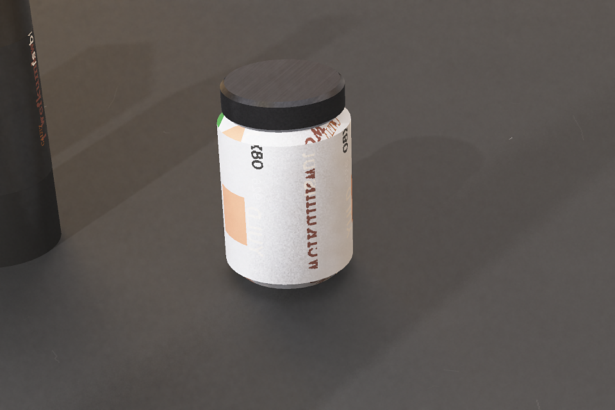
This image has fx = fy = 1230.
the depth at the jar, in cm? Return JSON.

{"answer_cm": 56}

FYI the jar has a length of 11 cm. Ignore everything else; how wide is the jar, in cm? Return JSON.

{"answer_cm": 6}

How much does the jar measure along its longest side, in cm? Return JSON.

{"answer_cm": 11}

